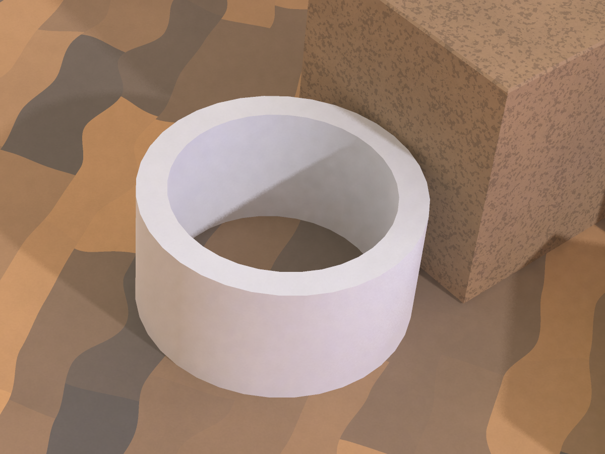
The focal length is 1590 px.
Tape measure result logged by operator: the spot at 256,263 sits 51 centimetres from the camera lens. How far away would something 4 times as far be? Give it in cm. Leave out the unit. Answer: 204
